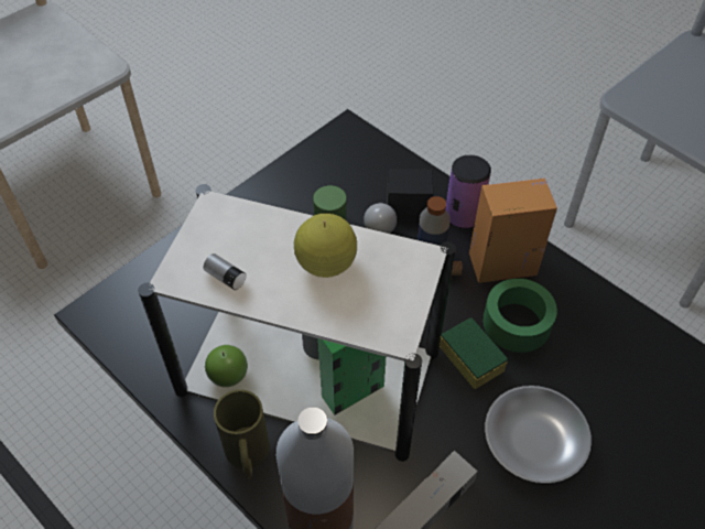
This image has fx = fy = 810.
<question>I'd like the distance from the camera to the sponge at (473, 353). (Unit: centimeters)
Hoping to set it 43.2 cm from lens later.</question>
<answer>122</answer>
